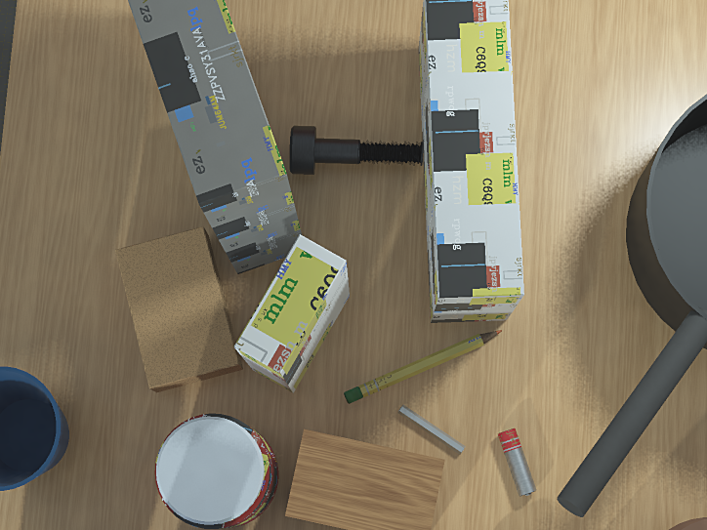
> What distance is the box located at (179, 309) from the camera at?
Looks like 48.5 in.
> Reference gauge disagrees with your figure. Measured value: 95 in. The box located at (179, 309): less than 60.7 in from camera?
No
